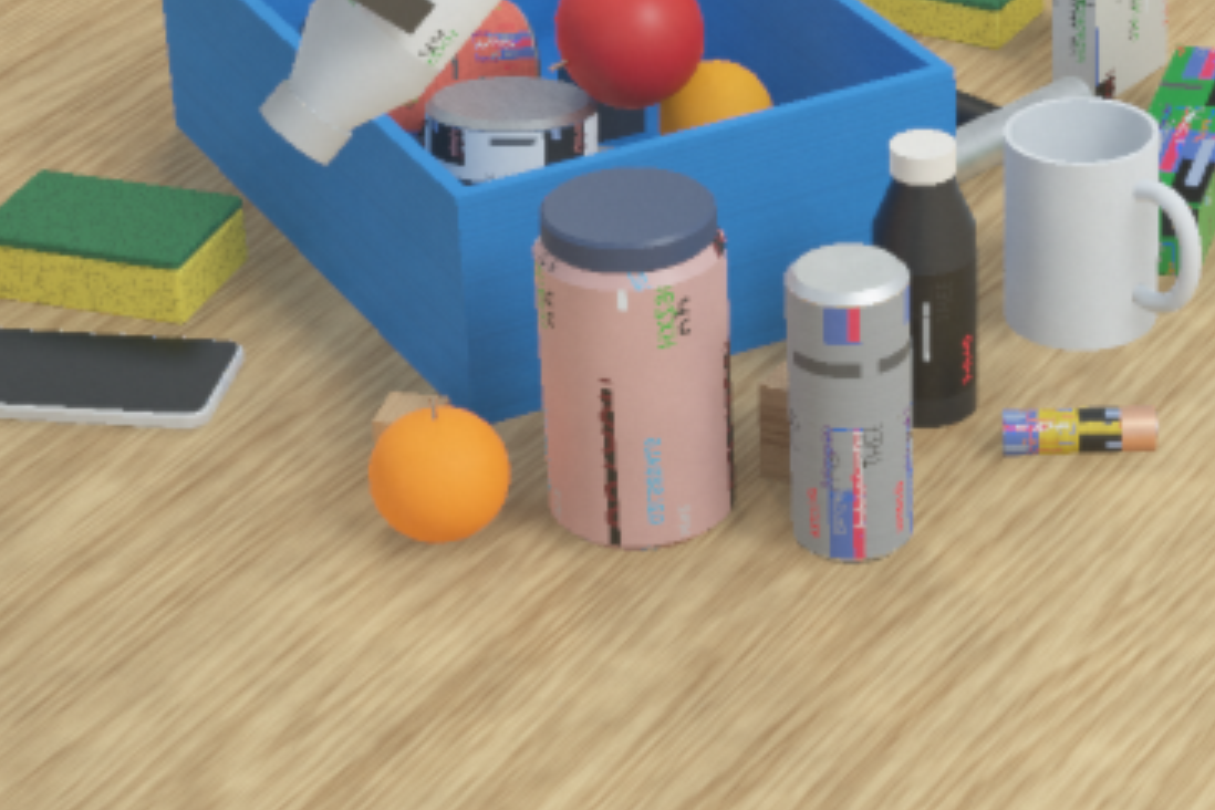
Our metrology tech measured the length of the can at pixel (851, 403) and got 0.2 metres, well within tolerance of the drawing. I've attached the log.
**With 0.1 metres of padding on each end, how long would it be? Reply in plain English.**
That would be 0.4 metres.

